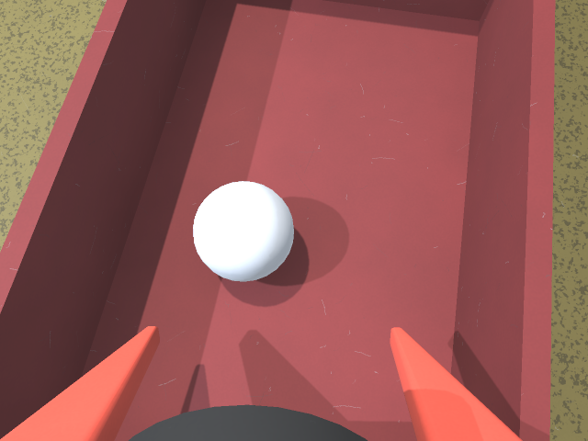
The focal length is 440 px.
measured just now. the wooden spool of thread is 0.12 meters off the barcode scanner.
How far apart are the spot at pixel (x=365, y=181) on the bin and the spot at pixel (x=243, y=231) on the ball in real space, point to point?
~0.072 meters
